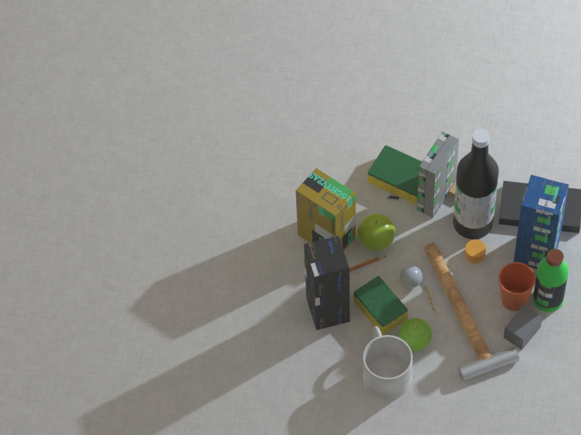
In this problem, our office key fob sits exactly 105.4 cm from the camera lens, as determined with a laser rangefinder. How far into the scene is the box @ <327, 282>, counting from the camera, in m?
3.64
